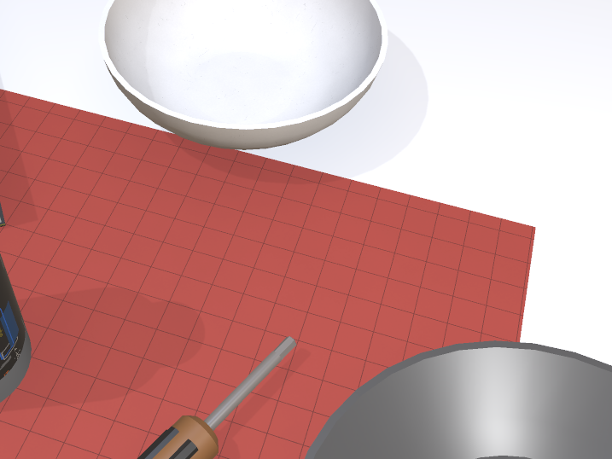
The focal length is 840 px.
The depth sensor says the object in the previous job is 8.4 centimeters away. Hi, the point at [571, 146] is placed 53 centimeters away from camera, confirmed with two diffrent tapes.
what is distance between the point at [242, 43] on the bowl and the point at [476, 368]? 27.6 centimeters
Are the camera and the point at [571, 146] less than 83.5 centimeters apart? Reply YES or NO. YES
